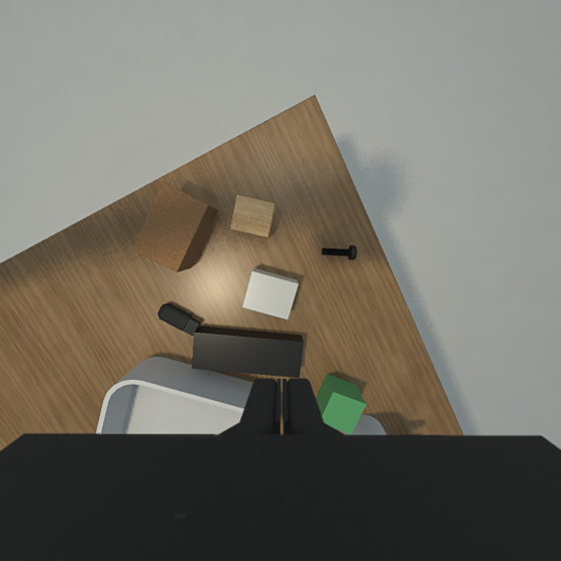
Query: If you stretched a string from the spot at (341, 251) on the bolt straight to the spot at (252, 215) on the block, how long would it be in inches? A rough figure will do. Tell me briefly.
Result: Around 5 inches, point to point.
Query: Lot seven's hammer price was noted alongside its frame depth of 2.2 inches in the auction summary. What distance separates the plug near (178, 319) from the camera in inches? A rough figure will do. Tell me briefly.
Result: Close to 14 inches.
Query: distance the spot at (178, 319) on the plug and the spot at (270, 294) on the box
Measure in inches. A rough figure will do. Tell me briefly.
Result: Around 5 inches, point to point.
